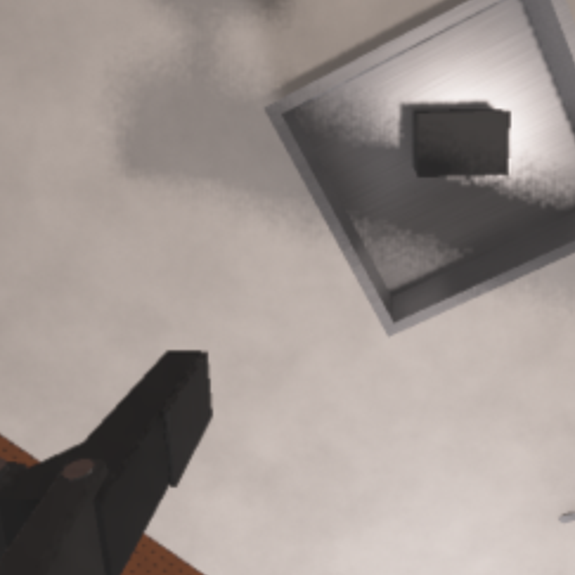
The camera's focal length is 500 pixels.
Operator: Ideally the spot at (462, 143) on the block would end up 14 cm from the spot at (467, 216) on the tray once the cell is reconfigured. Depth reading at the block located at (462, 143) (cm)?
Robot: 27.4
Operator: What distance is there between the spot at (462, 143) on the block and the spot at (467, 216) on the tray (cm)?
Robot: 7
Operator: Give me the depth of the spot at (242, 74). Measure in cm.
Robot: 32.5
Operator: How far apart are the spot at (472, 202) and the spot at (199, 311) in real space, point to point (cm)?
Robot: 21.7
